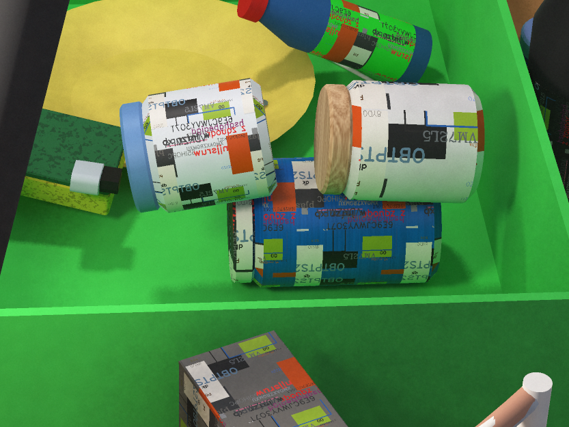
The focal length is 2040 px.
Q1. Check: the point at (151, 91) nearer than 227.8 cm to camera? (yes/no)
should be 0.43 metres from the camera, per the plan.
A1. Yes.

